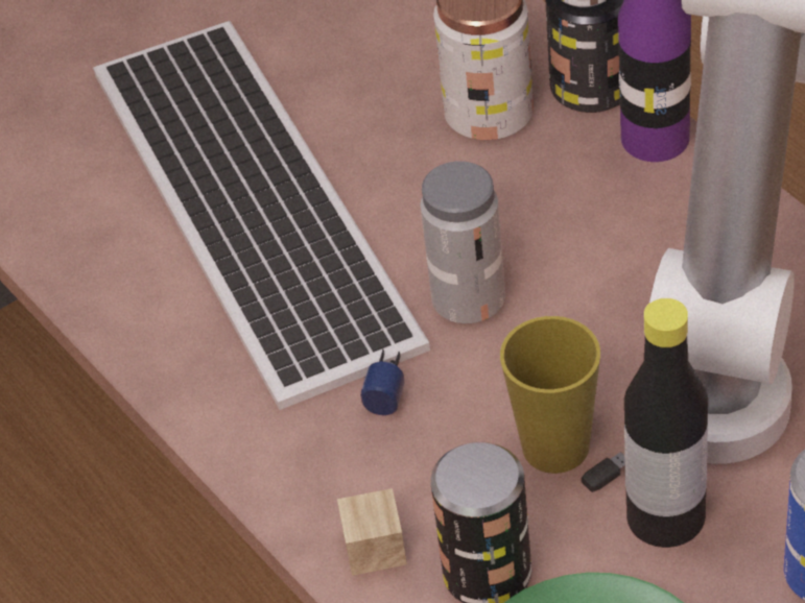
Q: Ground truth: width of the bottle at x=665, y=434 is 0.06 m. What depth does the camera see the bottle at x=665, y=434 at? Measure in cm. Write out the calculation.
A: Real size = 6.0 cm (your figure)
Edges: (624, 422), (707, 422)
Size in the image = 707 - 624 = 83 px
Focal length ≈ 2300 px
Distance from the camera = focal length × real size / size in the image = 2300 × 6.0 / 83 = 166.3 cm
